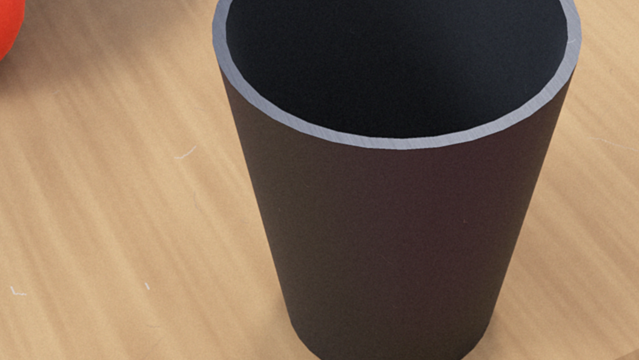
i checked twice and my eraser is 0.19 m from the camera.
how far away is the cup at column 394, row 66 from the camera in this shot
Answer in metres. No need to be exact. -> 0.32
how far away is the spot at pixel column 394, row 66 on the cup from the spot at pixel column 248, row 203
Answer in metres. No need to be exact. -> 0.07
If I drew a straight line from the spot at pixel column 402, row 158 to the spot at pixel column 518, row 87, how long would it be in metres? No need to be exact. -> 0.07
